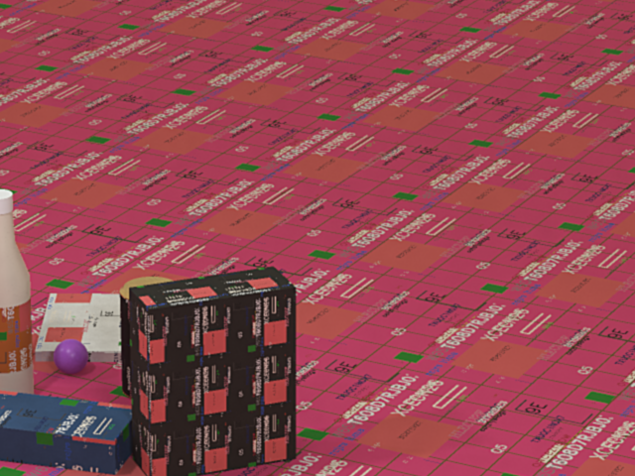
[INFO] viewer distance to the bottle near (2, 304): 3.1 meters
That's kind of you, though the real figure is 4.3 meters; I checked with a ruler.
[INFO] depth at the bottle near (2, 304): 4.3 meters
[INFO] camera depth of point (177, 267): 4.9 meters
